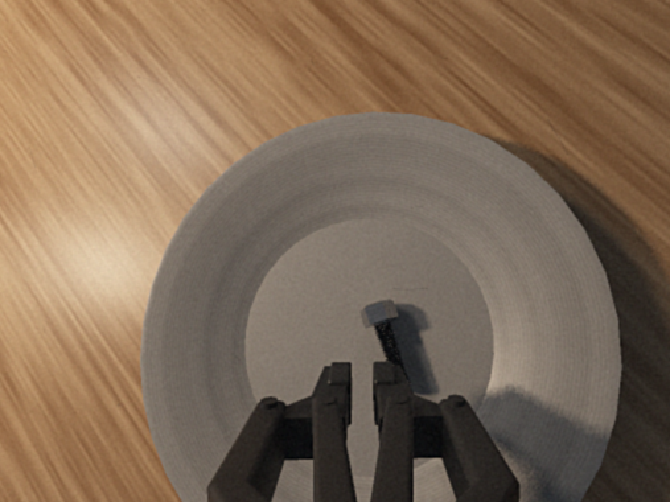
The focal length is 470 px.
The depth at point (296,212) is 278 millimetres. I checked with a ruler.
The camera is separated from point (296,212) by 278 millimetres.
